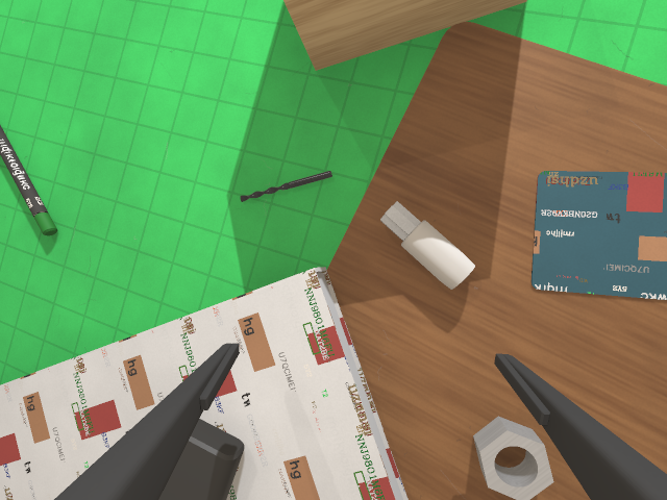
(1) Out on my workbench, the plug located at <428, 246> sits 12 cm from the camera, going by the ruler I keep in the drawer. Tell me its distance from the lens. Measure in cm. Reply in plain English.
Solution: The depth is 12 cm.
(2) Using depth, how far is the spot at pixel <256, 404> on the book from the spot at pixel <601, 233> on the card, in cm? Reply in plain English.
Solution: It comes to 13.7 cm.
